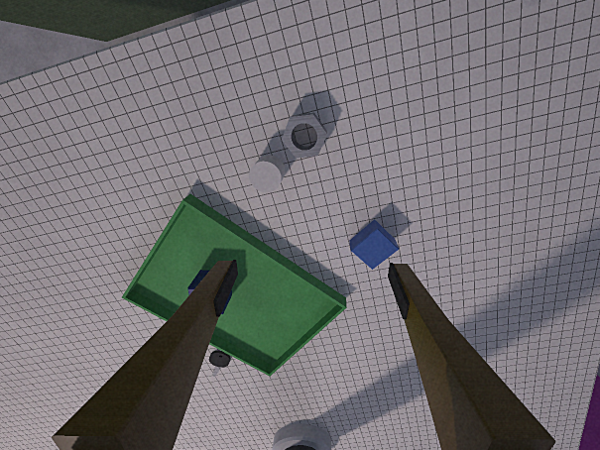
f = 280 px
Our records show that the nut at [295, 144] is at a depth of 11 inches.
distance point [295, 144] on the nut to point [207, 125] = 4 inches.
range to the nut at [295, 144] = 11 inches.
